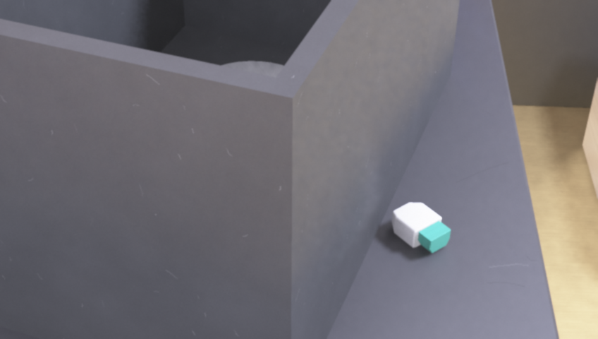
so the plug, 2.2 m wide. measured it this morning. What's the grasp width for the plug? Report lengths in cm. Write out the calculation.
2.2 m can't be right, so I'll go by the picture.
Distance: about 53.7 cm
Endpoints: (408, 243), (432, 211)
Size in the image = sqrt((432 - 408)^2 + (243 - 211)^2) = 40 px
Focal length: about 1010 px
Physical size = distance * size in the image / focal length = 53.7 * 40 / 1010 = 2.1 cm
